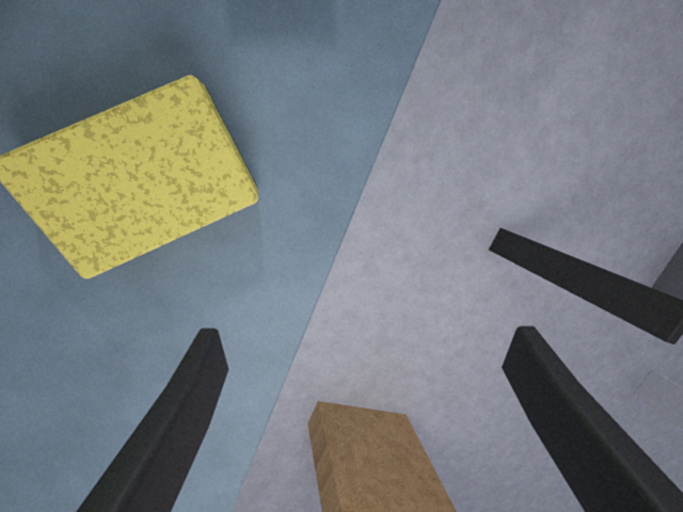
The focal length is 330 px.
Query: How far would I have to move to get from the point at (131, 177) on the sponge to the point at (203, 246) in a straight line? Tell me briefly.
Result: From the point at (131, 177) on the sponge to the point at (203, 246) it is 6.7 centimeters.
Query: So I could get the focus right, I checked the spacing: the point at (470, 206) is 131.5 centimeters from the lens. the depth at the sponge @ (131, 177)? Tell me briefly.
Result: The depth of the sponge @ (131, 177) is 17.9 centimeters.
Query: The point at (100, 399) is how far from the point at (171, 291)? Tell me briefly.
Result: The point at (171, 291) and the point at (100, 399) are 10.7 centimeters apart.
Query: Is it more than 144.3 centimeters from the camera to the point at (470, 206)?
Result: no
